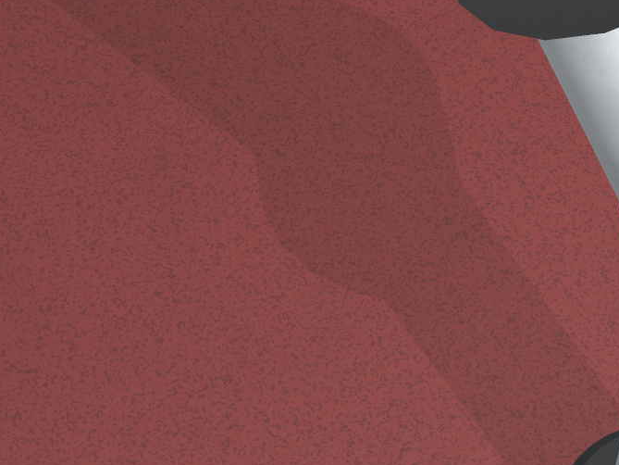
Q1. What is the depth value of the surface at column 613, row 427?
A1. Around 84.2cm

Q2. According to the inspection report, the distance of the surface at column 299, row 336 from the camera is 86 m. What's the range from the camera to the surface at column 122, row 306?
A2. Around 86.6cm

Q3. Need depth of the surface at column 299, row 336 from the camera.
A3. About 86cm, going by the photo. Is 86 m a typo?

